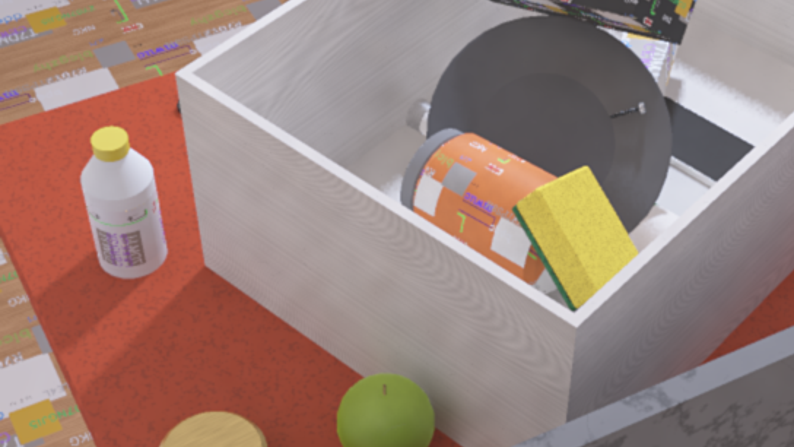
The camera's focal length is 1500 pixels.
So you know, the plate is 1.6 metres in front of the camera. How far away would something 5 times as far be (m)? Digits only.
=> 8
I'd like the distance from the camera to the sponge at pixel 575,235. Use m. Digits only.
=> 1.326
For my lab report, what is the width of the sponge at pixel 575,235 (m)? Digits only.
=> 0.079
